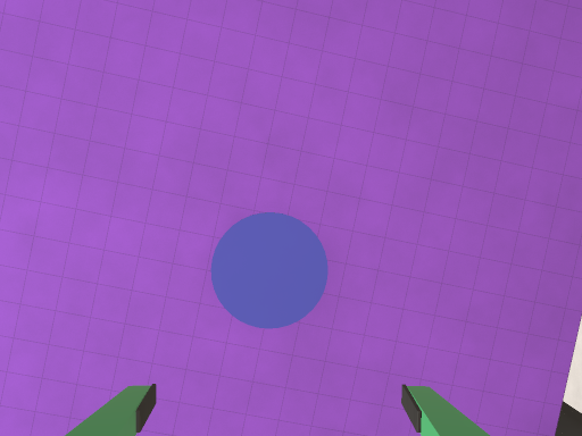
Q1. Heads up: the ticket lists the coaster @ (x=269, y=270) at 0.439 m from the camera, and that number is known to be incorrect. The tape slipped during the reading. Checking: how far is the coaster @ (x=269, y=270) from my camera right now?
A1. Roughly 0.403 m from the viewpoint.

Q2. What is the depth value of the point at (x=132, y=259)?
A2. About 0.399 m.

